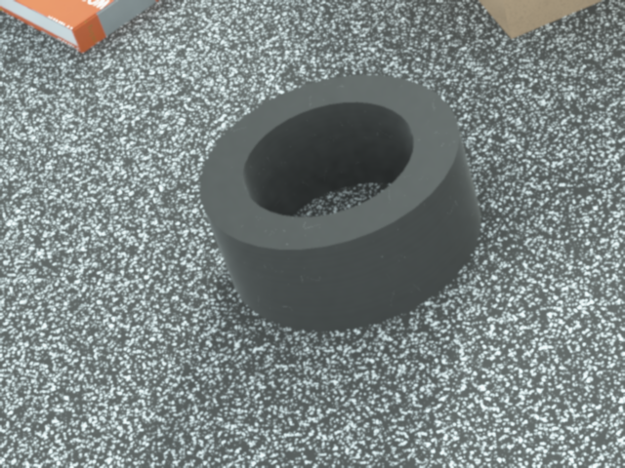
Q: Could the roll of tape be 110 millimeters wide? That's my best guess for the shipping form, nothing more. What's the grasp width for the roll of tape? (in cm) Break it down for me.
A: Depth ≈ 73.1 cm
Edges: (218, 245), (467, 162)
Apparent size = √((467 − 218)² + (245 − 162)²) = 262 px
Focal length ≈ 1720 px
Actual size = depth × apparent size / focal length = 73.1 × 262 / 1720 = 11.1 cm
